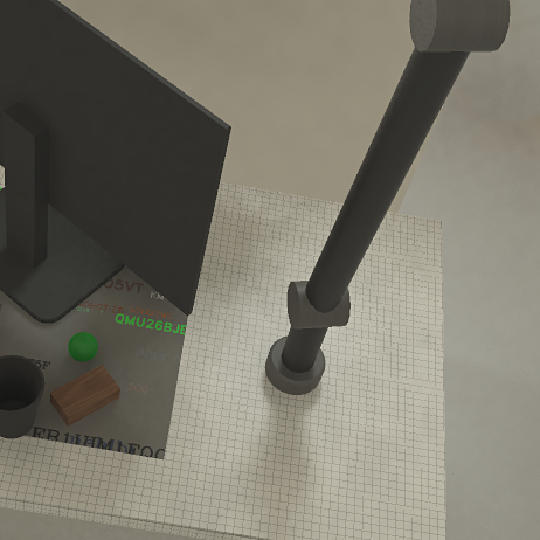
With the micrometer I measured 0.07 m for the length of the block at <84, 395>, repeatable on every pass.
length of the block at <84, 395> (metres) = 0.07
